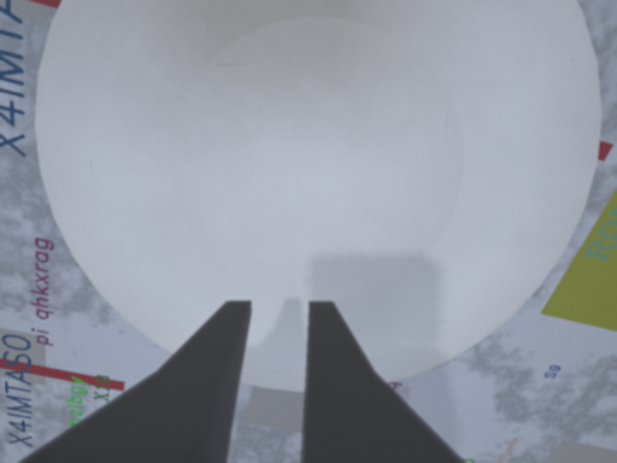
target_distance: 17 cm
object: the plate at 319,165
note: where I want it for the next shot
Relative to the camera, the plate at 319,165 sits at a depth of 21 cm.
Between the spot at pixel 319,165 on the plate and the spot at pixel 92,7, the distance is 11.4 cm.
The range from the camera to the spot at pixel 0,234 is 23.1 cm.
